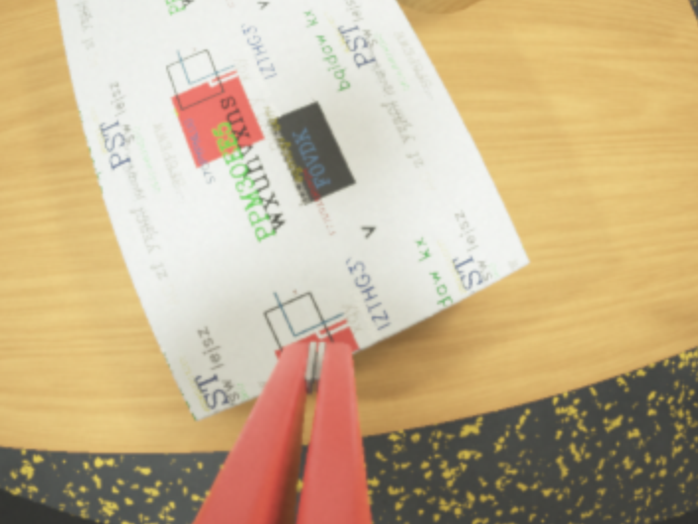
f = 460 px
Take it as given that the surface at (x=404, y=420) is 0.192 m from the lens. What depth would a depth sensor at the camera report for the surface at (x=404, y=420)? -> 0.192 m
